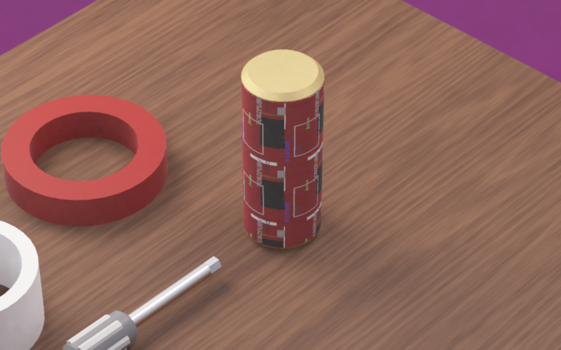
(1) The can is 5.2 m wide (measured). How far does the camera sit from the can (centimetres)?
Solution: 116 centimeters
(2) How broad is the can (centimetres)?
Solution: I think there's been a mix-up: it looks like 5.2 centimeters, not 5.2 m.
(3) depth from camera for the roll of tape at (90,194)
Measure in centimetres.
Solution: 122.8 centimeters
